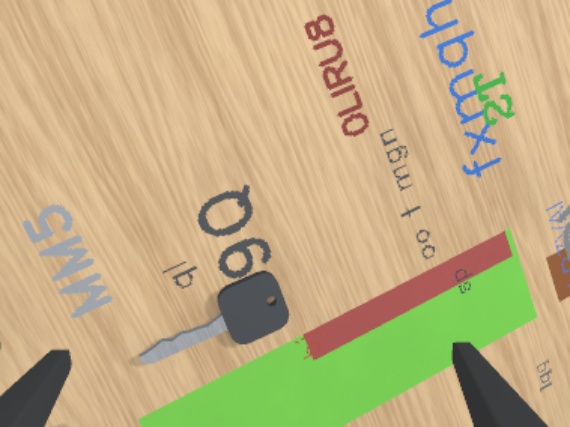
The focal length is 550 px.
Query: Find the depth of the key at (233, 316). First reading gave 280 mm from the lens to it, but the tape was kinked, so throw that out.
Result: Looks like 220 mm.
